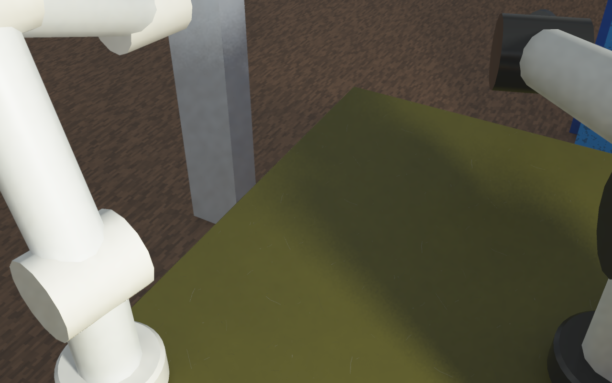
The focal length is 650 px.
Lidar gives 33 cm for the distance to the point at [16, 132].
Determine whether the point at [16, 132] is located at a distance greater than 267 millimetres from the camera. Yes
